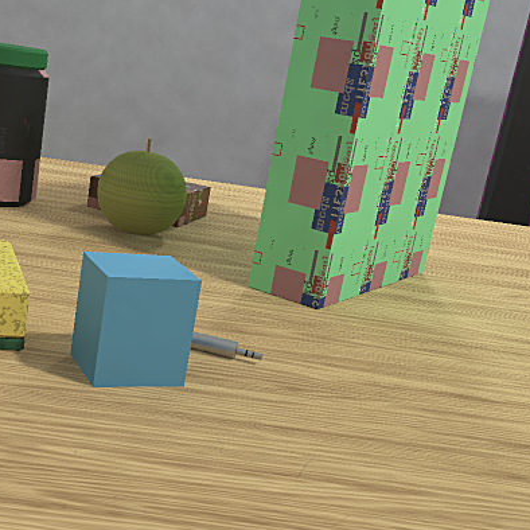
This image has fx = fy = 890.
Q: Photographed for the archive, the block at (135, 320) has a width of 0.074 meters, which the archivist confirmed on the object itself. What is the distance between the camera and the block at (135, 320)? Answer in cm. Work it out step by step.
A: Real size ≈ 7.4 cm (from the question)
Endpoints: (75, 314), (192, 329)
Size in pixels = √((192 − 75)² + (329 − 314)²) = 118 px
Depth = focal length × real size ÷ size in pixels = 890 × 7.4 ÷ 118 = 55.8 cm
